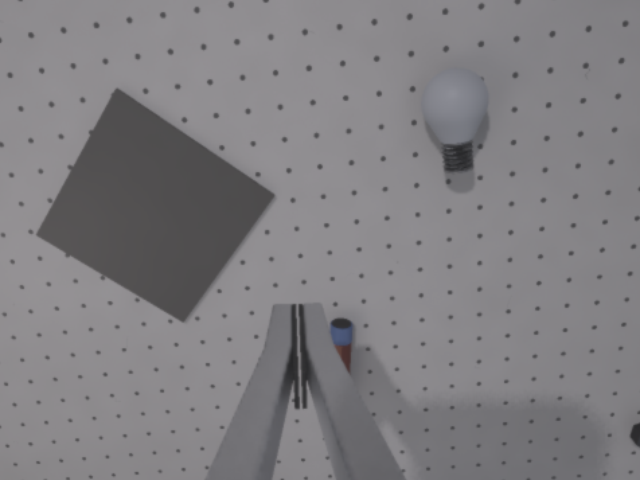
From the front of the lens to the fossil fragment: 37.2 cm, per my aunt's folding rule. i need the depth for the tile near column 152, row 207 about 22.8 cm
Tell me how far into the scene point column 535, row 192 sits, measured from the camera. about 23.4 cm
